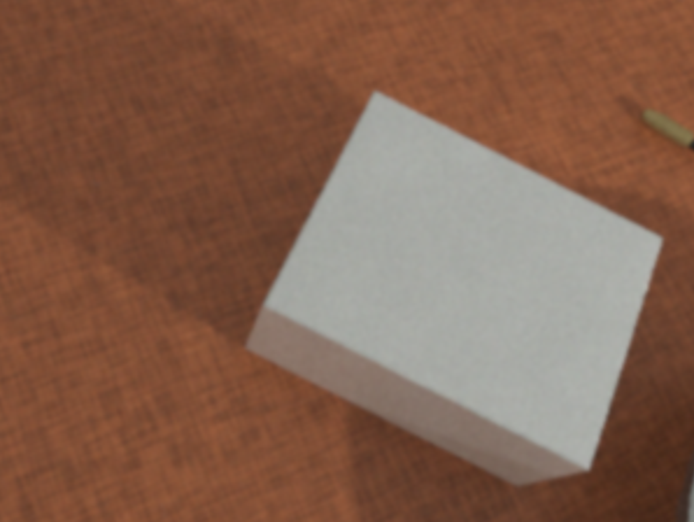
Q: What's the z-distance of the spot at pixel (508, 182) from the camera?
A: ~33.1 cm
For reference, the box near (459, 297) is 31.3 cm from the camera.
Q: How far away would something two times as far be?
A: 62.6 cm
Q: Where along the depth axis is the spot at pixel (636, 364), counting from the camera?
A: ~39.1 cm
